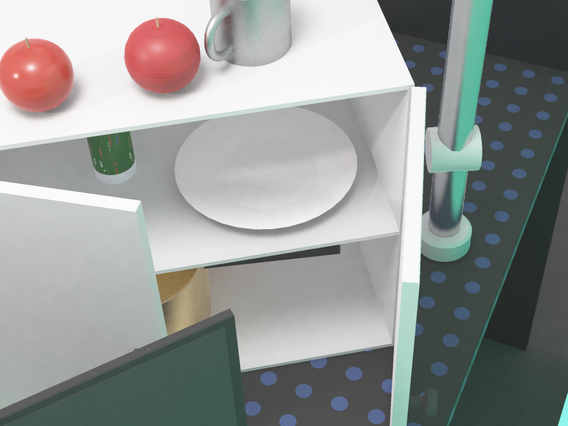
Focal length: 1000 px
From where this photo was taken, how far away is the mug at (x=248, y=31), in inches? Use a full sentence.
Measured from the camera, the mug at (x=248, y=31) is 38.3 inches away.

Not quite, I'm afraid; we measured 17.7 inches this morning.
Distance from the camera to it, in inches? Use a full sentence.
The camera is separated from the mug at (x=248, y=31) by 17.7 inches.

